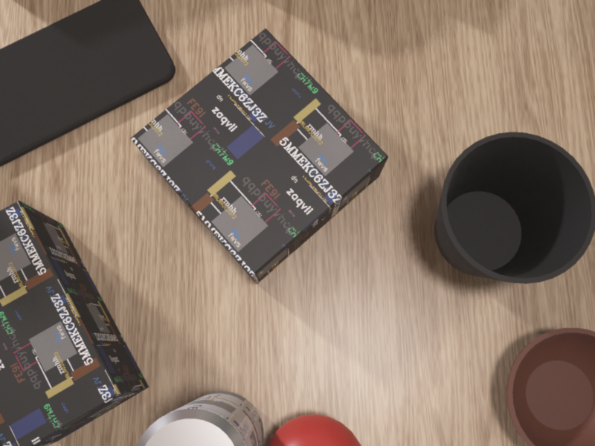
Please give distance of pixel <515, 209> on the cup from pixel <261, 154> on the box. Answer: Estimated: 177 millimeters.
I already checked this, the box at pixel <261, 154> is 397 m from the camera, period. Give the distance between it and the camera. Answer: About 397 millimeters, going by the photo. Is 397 m a typo?
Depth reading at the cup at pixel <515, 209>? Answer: Close to 437 millimeters.
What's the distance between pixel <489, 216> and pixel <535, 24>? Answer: About 150 millimeters, straight-line.
